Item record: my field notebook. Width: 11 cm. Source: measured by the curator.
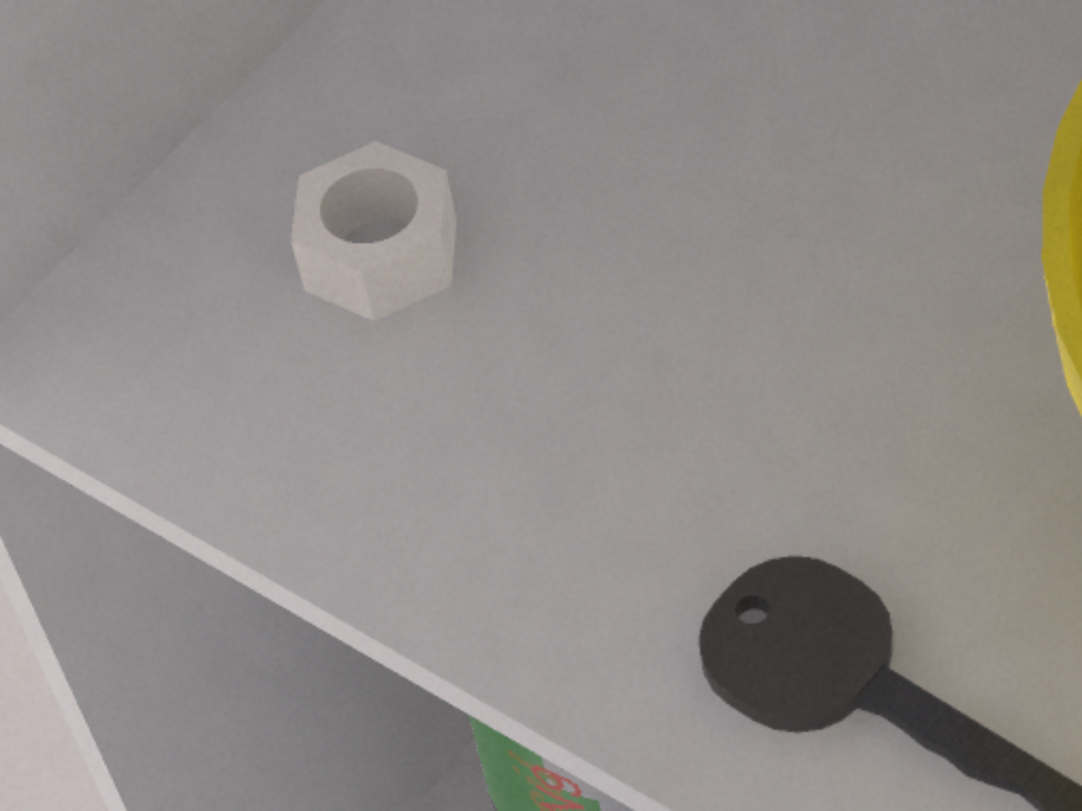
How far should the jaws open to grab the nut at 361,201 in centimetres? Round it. Measured across, the nut at 361,201 comes to 2 cm.
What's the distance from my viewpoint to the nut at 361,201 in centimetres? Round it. The nut at 361,201 sits 40 cm from the camera.
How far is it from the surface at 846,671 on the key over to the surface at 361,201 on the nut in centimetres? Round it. The vector from the surface at 846,671 on the key to the surface at 361,201 on the nut has a length of 10 cm.
